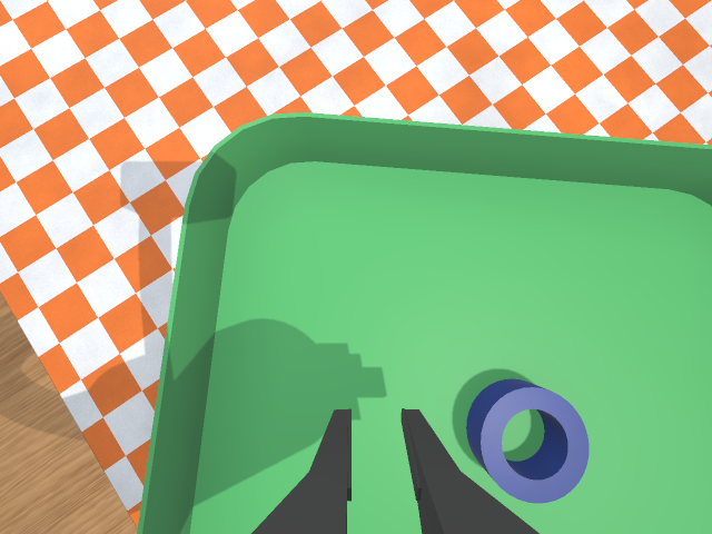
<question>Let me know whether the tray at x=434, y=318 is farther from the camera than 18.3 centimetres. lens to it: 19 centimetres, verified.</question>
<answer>Yes</answer>
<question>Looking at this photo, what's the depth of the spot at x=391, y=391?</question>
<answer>That's 18.4 centimetres.</answer>
